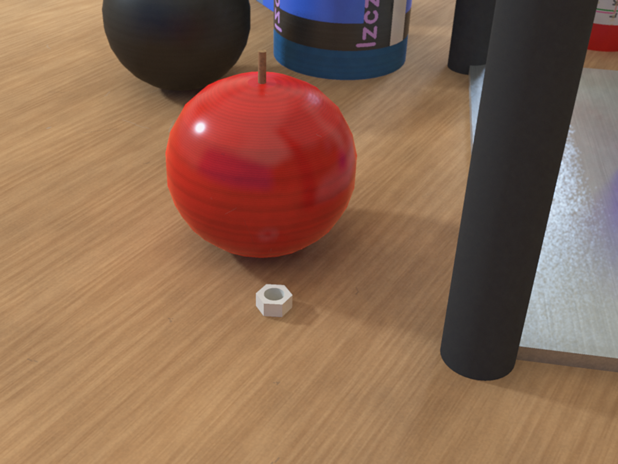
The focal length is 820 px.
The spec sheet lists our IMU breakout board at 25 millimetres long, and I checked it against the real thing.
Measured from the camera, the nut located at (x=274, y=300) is 246 millimetres away.
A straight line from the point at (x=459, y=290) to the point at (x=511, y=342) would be 21 millimetres long.
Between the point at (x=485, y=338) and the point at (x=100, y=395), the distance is 104 millimetres.
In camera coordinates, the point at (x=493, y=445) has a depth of 208 millimetres.
